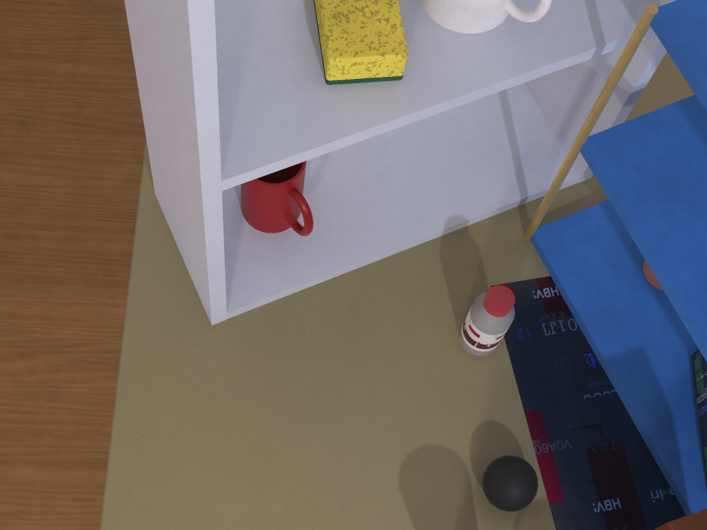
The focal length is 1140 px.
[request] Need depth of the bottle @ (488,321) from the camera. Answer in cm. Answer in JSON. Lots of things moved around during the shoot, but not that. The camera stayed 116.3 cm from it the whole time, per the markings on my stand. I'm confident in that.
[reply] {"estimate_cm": 116.3}
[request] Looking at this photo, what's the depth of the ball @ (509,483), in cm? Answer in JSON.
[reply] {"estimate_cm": 113.3}
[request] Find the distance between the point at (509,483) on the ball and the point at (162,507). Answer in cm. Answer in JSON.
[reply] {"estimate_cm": 34.9}
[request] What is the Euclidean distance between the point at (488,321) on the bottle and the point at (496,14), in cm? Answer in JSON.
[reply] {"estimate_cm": 32.1}
